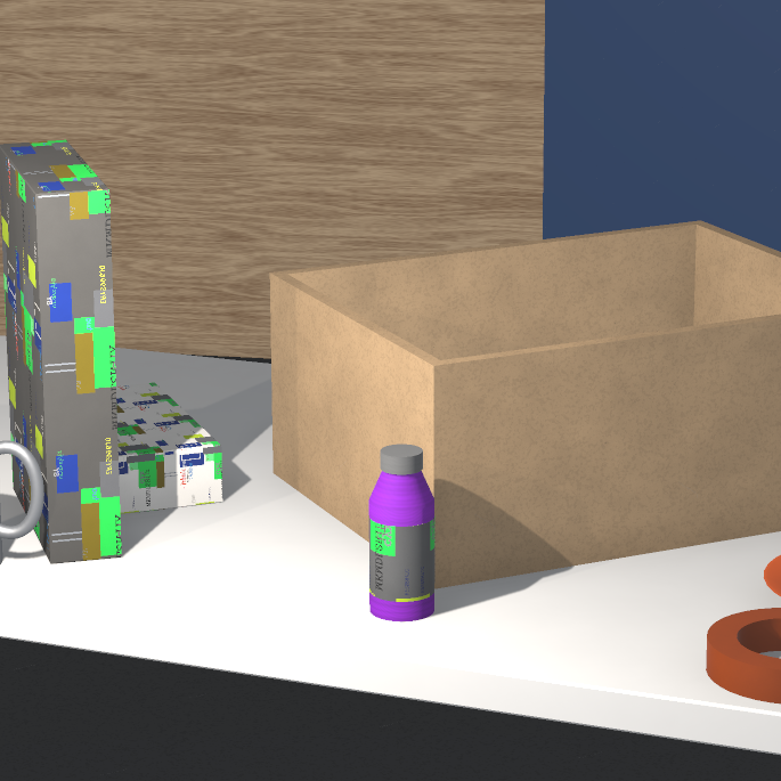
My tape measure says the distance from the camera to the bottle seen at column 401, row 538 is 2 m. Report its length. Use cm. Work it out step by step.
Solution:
Depth: about 200.0 cm (given)
Endpoints: (401, 445), (401, 620)
Size in pixels = 620 - 445 = 175 px
Focal length: about 2900 px
Physical size = depth * size in pixels / focal length = 200.0 * 175 / 2900 = 12.1 cm
